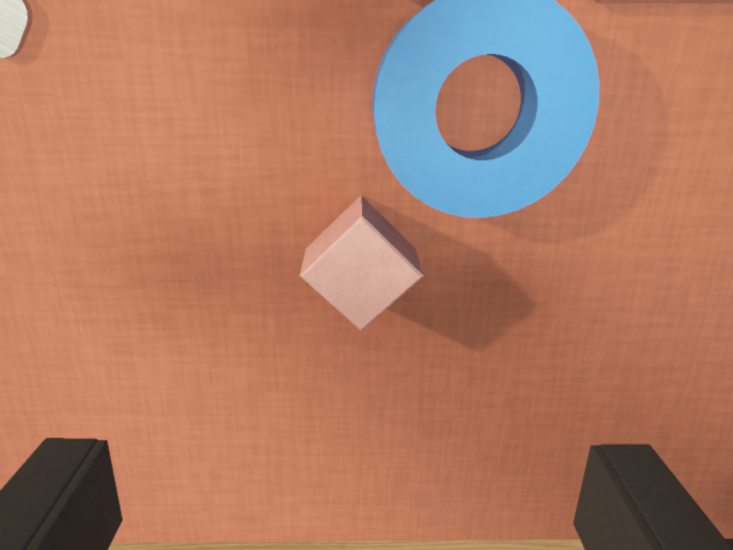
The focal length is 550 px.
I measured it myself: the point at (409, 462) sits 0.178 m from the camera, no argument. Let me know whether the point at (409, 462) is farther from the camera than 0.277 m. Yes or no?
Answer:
No
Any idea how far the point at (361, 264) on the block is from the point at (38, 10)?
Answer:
0.094 m
